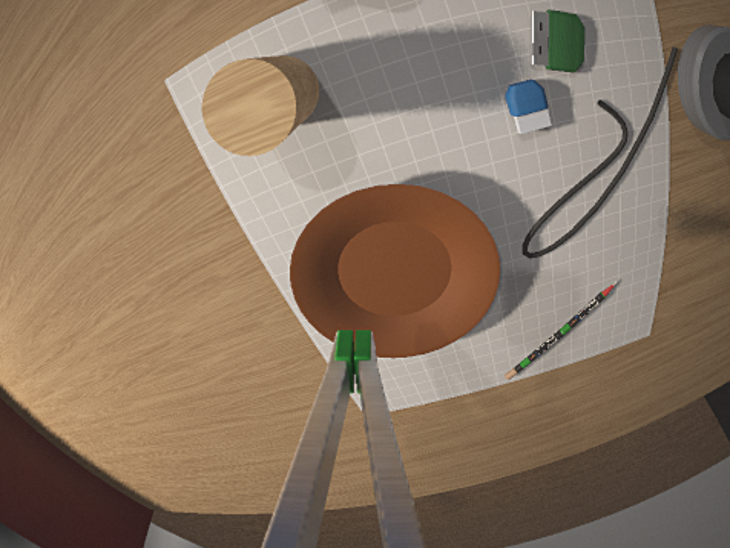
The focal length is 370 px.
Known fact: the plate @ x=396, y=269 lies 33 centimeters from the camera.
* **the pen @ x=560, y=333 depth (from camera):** 36.6 centimeters.
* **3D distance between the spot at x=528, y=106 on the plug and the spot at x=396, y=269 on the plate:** 17.9 centimeters.
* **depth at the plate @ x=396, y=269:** 33 centimeters.
